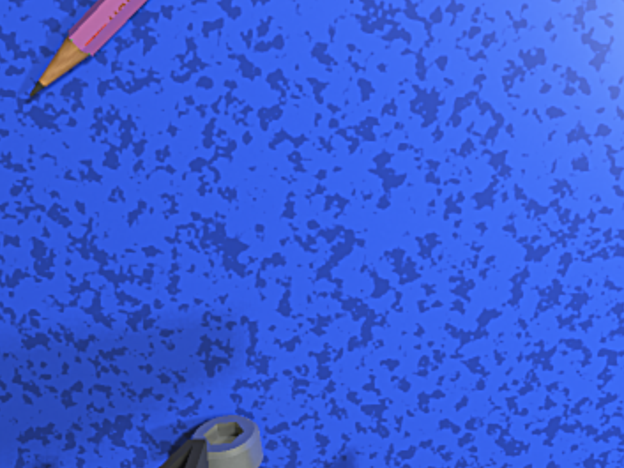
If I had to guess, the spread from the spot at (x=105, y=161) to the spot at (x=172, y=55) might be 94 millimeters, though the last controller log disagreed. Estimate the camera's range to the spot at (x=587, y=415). The spot at (x=587, y=415) sits about 254 millimeters away.
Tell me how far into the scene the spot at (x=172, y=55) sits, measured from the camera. Its depth is about 217 millimeters.
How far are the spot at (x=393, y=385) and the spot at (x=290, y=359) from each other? Close to 39 millimeters.
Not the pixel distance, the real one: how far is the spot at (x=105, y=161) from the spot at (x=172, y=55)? It's about 43 millimeters.
